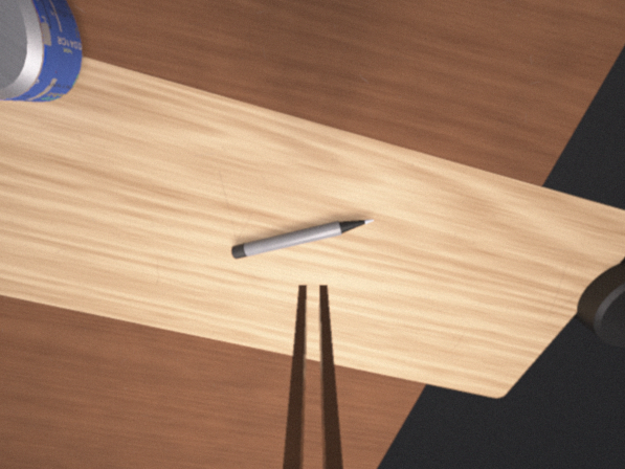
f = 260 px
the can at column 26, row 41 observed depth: 5.5 inches
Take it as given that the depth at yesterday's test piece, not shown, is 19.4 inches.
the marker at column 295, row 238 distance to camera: 8.3 inches
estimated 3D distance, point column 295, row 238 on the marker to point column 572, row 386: 84.4 inches
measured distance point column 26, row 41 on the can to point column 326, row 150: 7.1 inches
